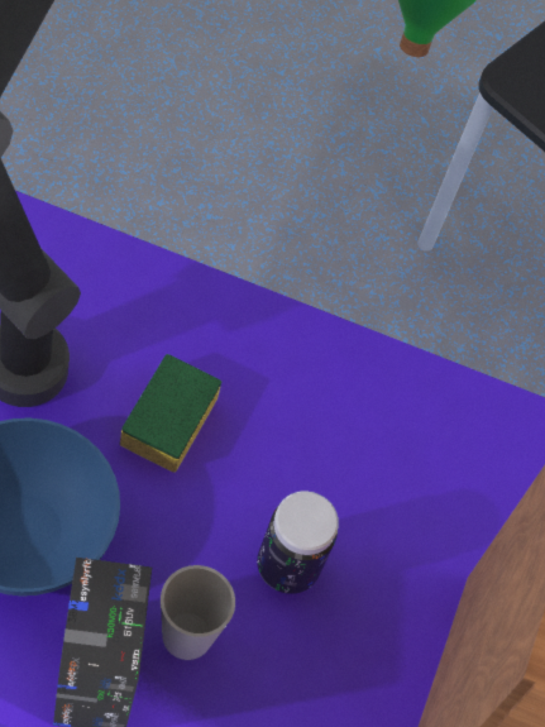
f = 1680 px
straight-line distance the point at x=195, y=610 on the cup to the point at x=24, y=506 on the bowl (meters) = 0.19
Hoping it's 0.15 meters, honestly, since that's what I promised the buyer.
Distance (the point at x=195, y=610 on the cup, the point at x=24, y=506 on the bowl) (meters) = 0.19
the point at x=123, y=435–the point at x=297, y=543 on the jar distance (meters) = 0.22
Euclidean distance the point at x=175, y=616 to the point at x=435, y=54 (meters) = 1.8
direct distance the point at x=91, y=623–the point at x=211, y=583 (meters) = 0.16
